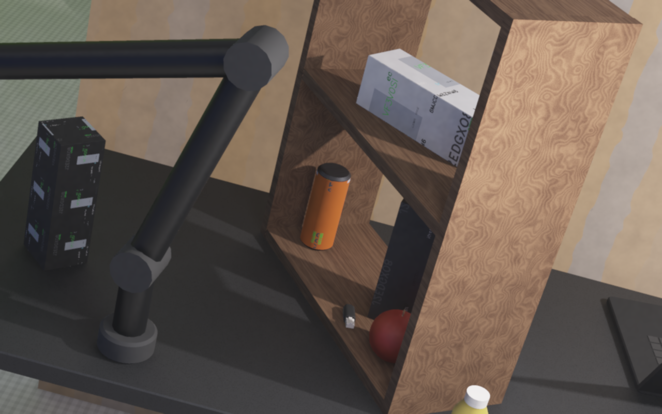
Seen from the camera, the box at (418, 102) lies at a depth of 1.72 m.
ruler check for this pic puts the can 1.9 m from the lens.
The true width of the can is 0.05 m.
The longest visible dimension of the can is 0.14 m.
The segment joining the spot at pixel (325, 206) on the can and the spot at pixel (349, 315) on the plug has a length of 0.19 m.
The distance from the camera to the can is 1.9 m.
